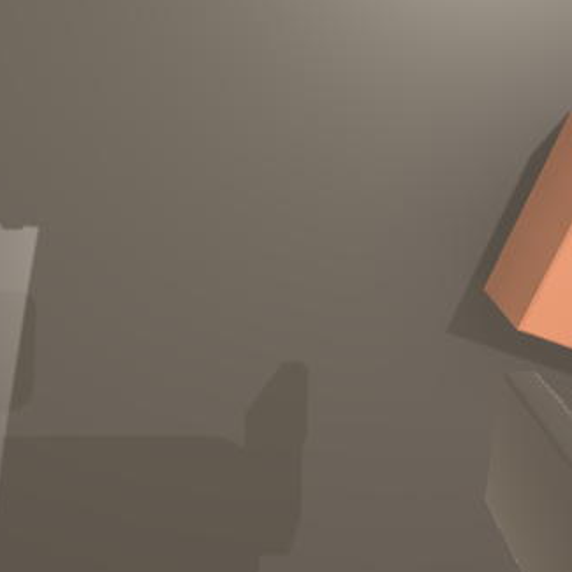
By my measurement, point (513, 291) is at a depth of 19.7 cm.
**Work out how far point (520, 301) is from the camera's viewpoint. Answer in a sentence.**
In camera coordinates, point (520, 301) has a depth of 19.1 cm.

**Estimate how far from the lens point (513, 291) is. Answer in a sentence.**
The depth at point (513, 291) is 19.7 cm.

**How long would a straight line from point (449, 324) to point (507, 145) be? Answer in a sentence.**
A straight line from point (449, 324) to point (507, 145) would be 5.8 cm long.

